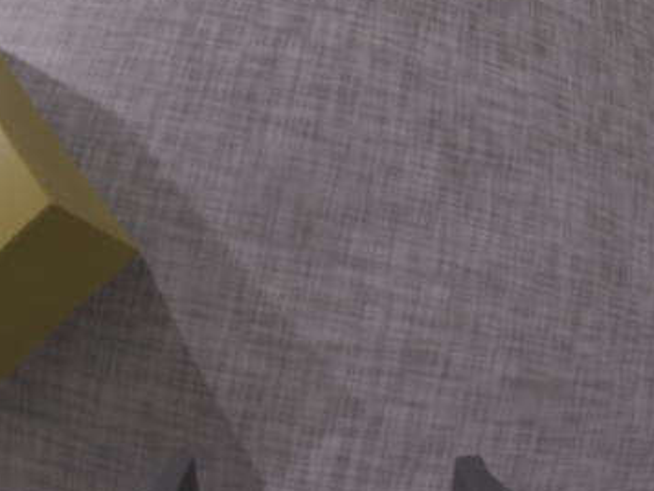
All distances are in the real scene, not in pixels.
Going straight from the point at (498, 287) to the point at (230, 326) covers 10.9 cm.
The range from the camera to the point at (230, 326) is 18.3 cm.
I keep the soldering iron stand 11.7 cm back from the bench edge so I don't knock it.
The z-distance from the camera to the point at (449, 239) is 20 cm.
